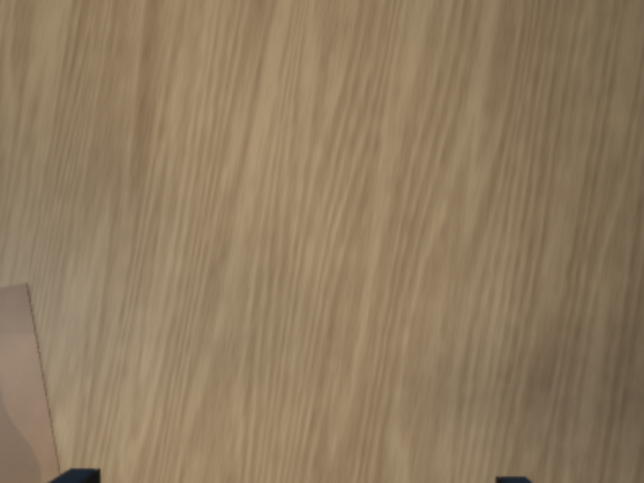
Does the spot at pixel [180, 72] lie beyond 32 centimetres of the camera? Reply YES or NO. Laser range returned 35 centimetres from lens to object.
YES.
